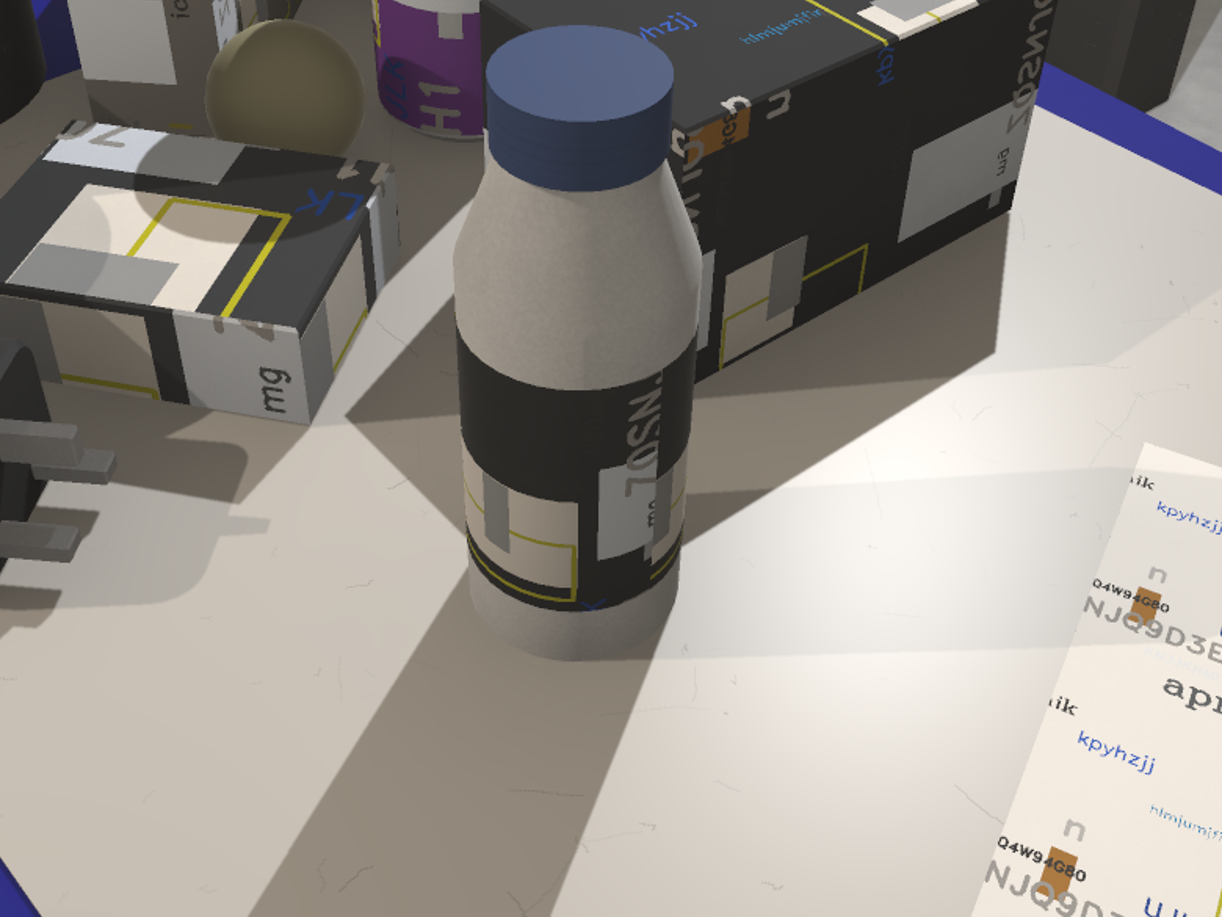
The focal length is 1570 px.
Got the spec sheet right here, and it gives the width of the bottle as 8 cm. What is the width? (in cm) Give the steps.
True size = 8.0 cm (from the question)
No estimate is needed, so the answer is 8.0 cm.
